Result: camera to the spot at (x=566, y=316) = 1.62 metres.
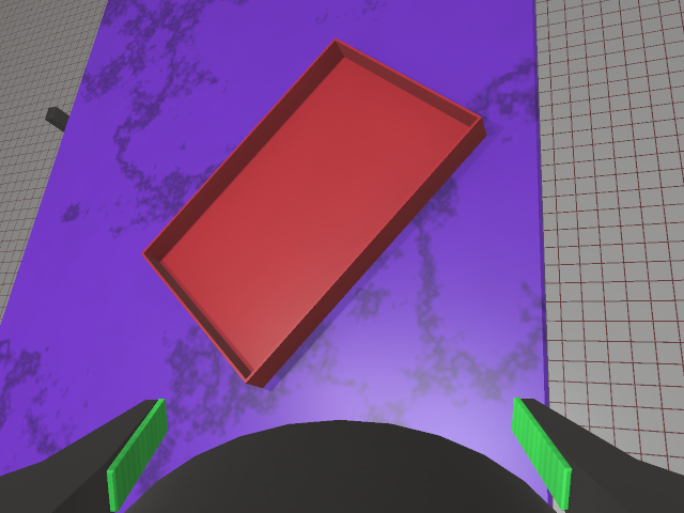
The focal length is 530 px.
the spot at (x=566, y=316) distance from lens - 1.62 metres
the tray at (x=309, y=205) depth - 0.61 metres
